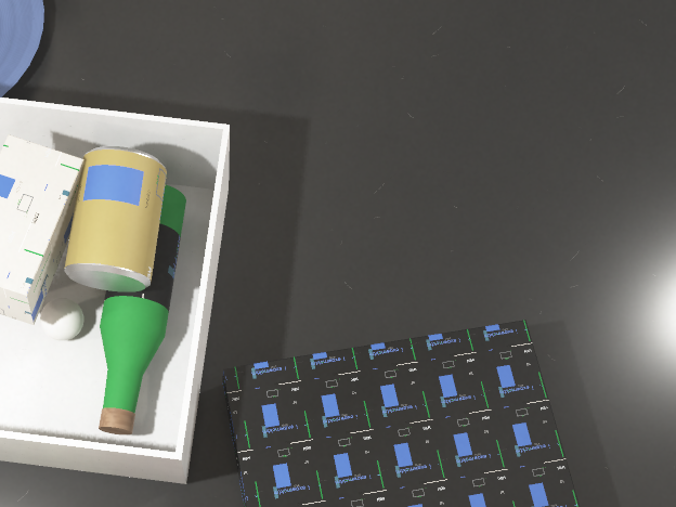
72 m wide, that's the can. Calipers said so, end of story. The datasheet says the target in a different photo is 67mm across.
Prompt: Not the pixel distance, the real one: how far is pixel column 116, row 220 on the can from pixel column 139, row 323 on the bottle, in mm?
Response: I'd say 100mm.

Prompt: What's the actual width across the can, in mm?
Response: 72 m can't be right. It looks like about 72mm.

